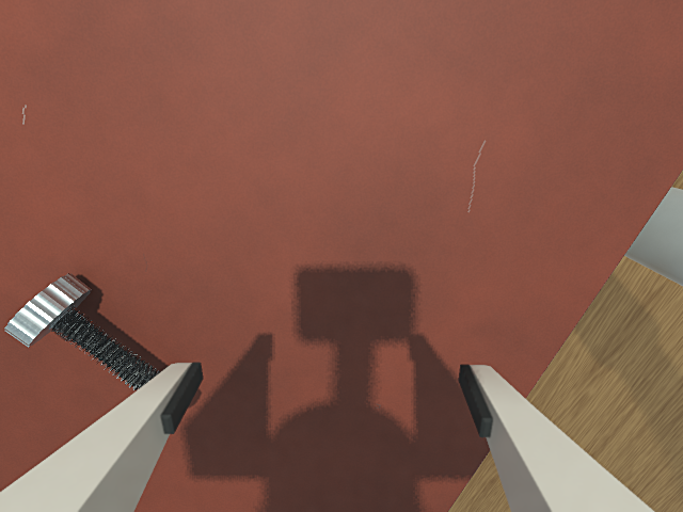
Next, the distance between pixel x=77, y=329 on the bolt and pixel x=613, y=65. That's roughly 21.7 cm.
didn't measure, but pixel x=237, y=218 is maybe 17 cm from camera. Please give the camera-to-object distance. Depth: 15.8 cm.
